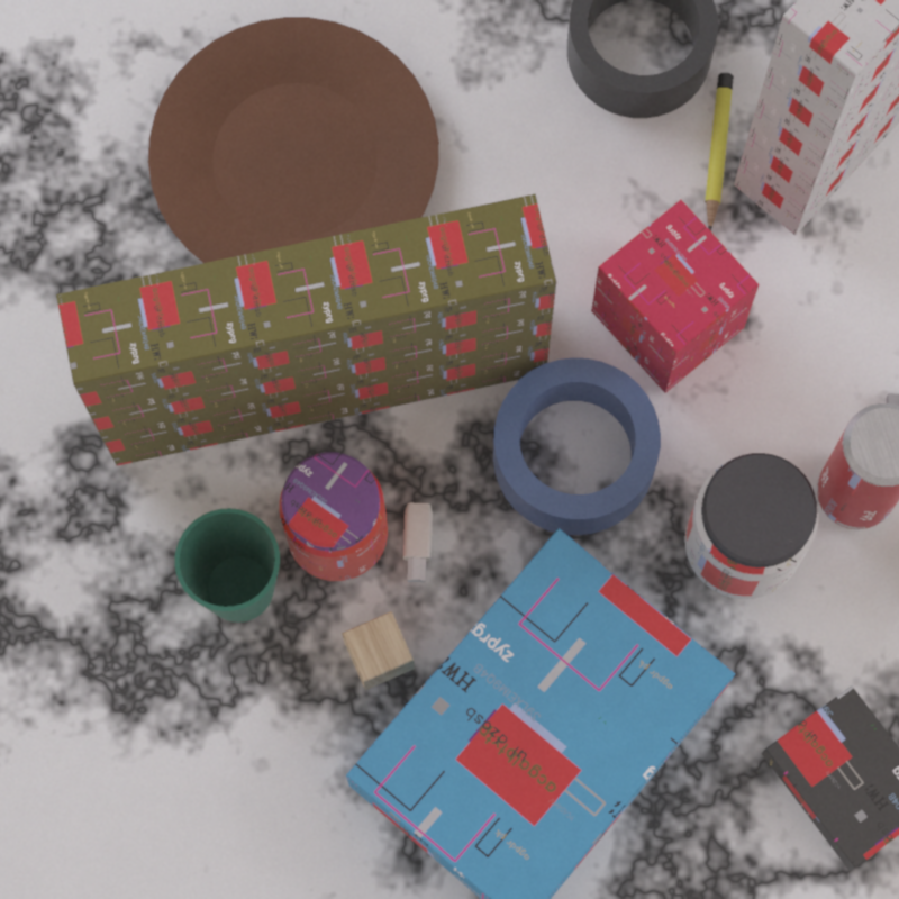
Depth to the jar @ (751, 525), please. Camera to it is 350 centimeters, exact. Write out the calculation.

Depth ≈ 350.0 cm (as stated)
There's nothing to calculate: the depth is 350.0 cm.
